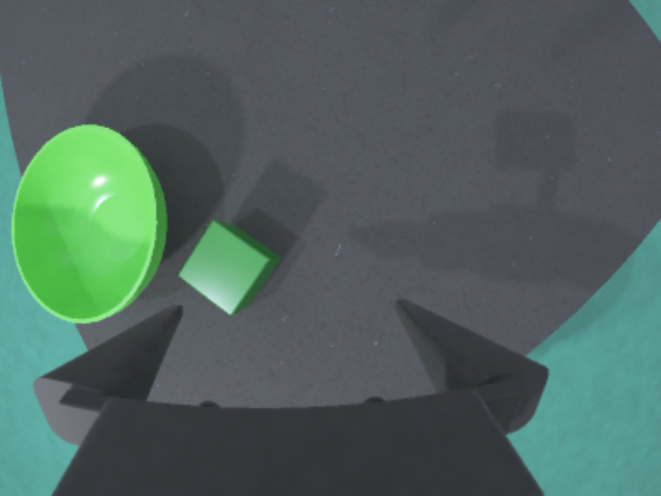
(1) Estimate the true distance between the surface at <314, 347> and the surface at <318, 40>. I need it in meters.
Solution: 0.26
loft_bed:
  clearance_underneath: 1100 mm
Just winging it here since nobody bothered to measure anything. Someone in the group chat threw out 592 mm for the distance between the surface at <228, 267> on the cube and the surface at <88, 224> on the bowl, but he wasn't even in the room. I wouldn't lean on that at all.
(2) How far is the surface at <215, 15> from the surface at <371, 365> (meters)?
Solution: 0.346
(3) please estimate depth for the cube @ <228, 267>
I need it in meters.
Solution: 0.244
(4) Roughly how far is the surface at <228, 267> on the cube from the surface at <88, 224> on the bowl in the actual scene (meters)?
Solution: 0.164
